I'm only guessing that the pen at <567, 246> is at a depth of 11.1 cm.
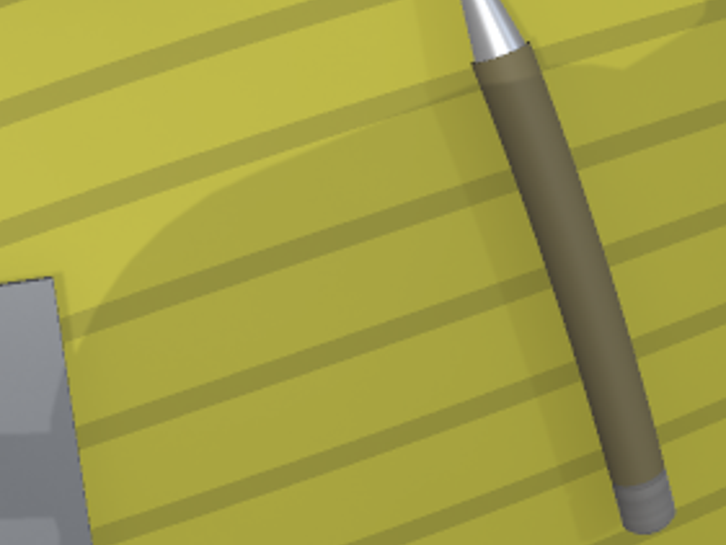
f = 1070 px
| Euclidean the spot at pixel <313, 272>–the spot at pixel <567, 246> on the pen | 3.4 cm |
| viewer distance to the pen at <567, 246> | 14 cm |
